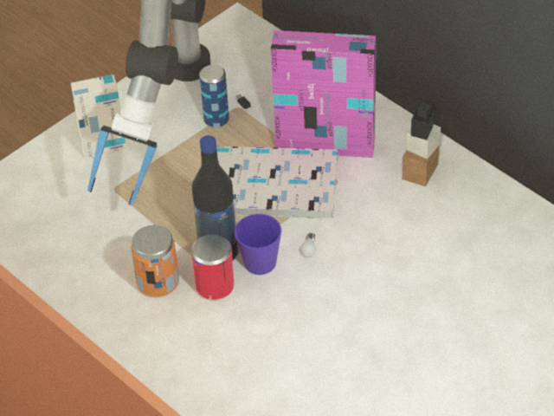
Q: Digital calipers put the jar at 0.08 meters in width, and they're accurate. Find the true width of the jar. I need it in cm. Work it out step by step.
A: Physical size = 8.0 cm (your figure)
Answer: 8.0 cm
